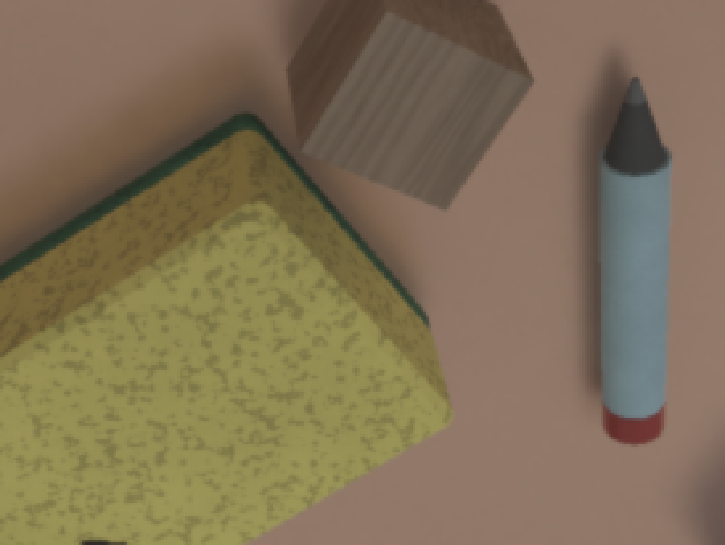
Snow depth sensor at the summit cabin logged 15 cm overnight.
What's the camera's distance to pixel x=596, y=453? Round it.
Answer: 35 cm
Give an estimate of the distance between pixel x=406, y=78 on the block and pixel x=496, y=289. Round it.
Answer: 9 cm
